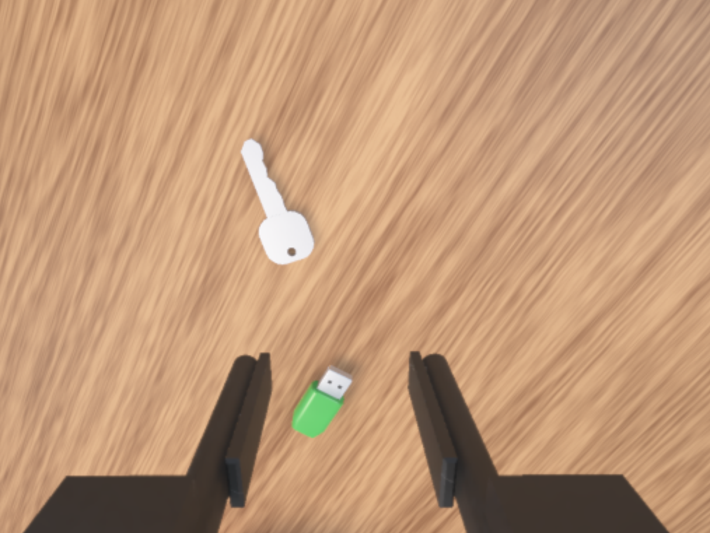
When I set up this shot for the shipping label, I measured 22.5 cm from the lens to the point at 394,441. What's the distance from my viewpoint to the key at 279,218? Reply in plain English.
The range from the camera to the key at 279,218 is 18.5 cm.
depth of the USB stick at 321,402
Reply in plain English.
The USB stick at 321,402 is at a depth of 20.6 cm.
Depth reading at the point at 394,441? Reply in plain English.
The z-distance from the camera to the point at 394,441 is 22.5 cm.
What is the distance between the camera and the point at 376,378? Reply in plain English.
The distance from the camera to the point at 376,378 is 21.3 cm.
